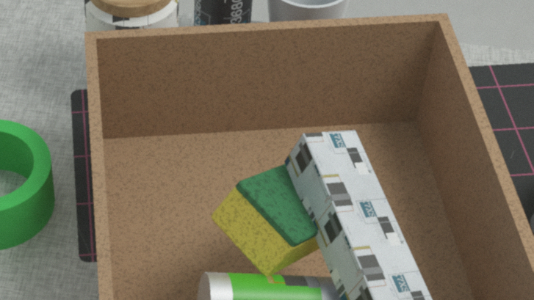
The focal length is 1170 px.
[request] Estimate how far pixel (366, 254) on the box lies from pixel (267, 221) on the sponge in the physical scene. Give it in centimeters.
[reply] 7.1 cm
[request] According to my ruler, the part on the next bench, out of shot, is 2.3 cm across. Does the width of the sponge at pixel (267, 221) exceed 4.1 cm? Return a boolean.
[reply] true
